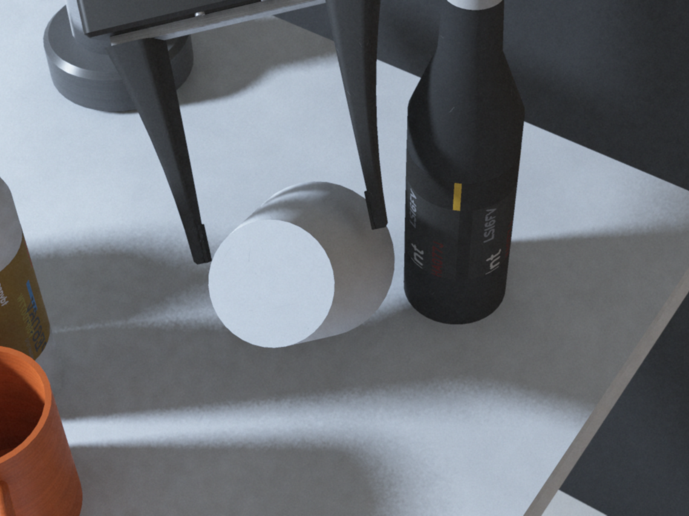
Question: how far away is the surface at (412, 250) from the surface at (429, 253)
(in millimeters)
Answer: 16 mm

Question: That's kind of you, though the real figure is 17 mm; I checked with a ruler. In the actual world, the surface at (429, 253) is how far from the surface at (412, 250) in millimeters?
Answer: 17 mm

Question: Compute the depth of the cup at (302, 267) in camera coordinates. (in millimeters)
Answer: 672 mm

